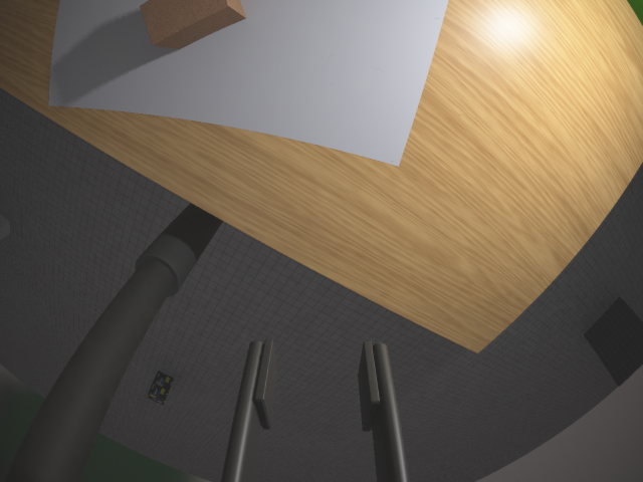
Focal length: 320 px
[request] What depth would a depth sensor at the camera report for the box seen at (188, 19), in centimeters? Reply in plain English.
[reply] The depth of the box seen at (188, 19) is 25.4 centimeters.
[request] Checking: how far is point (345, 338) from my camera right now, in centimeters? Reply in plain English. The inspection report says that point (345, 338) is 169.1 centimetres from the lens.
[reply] In camera coordinates, point (345, 338) has a depth of 169.1 centimeters.
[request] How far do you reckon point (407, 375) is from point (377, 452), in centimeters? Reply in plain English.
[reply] The direct distance between point (407, 375) and point (377, 452) works out to 203.4 centimeters.
